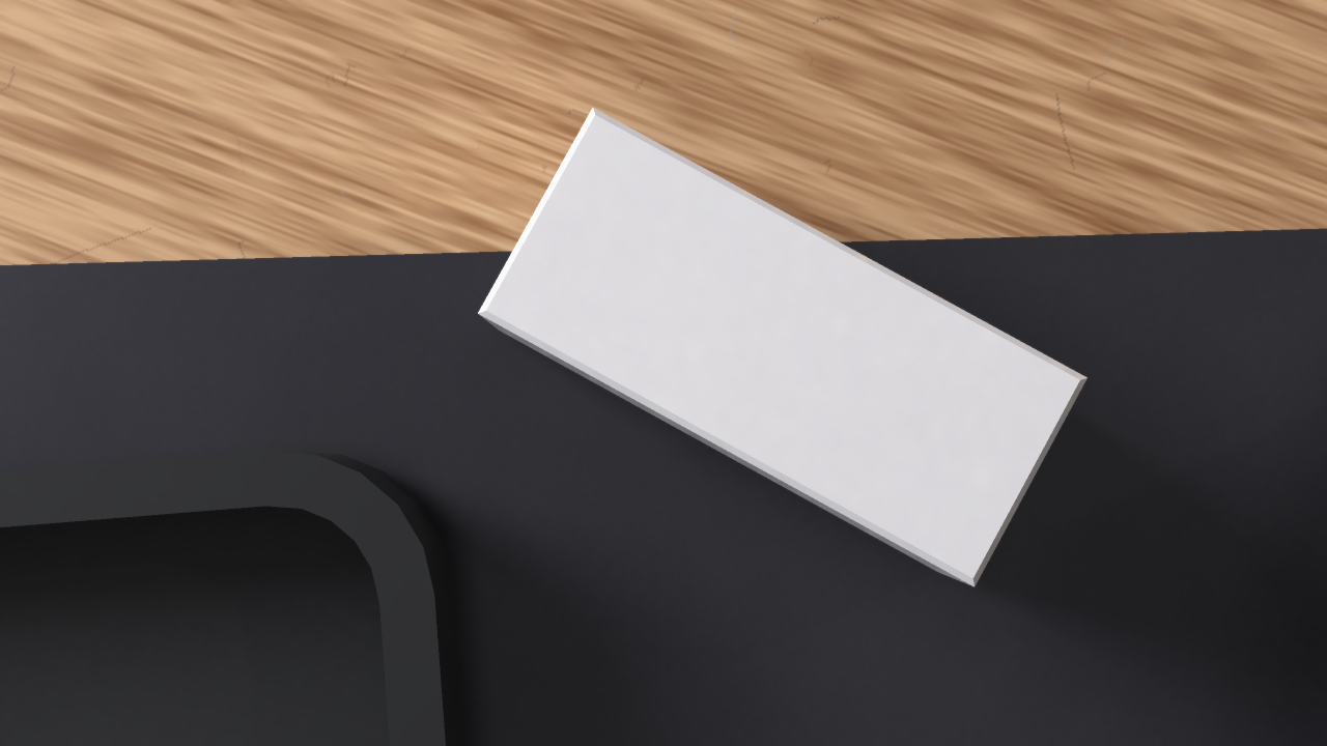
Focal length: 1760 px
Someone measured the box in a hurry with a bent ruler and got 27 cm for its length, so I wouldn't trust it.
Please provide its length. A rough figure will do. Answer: 7 cm.
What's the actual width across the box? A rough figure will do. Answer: 3 cm.
